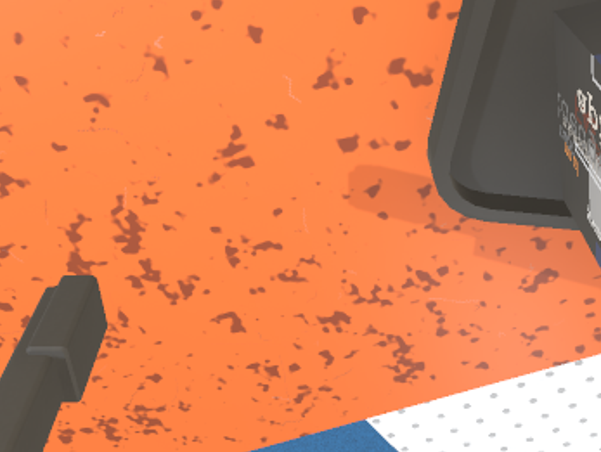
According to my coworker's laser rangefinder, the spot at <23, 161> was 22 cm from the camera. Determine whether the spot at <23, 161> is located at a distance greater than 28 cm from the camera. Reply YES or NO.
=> NO
